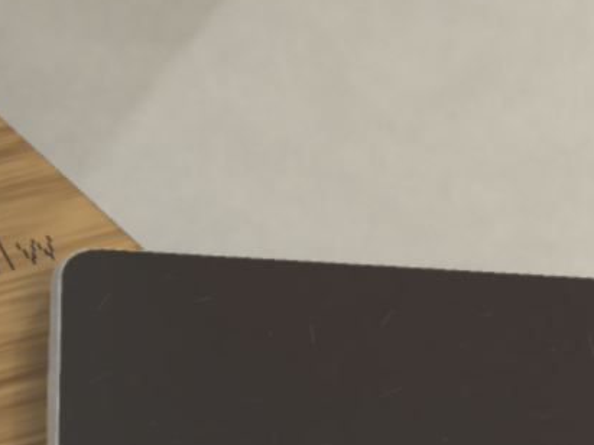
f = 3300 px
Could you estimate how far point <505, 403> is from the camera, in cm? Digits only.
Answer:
68.5
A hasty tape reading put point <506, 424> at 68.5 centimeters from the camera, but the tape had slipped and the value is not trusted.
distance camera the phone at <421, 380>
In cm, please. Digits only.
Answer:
68.7
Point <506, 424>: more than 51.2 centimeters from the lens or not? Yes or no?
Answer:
Yes
